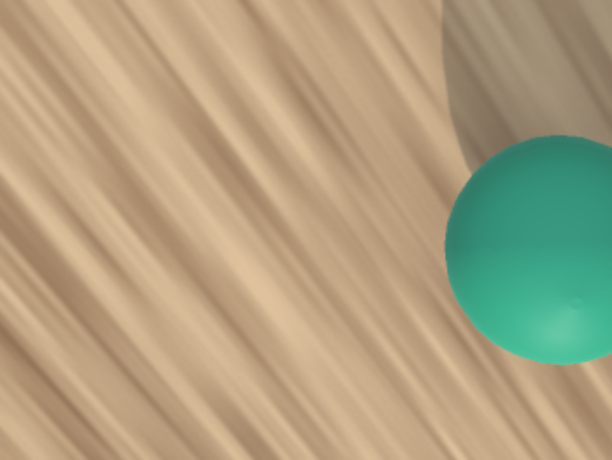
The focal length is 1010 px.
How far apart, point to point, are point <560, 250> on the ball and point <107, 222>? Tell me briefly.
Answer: I get 9.1 centimeters.
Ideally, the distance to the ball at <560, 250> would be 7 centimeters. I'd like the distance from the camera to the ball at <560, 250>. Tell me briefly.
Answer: It's about 15.4 centimeters away.
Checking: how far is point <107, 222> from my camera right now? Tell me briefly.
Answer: I'd say 20.1 centimeters.
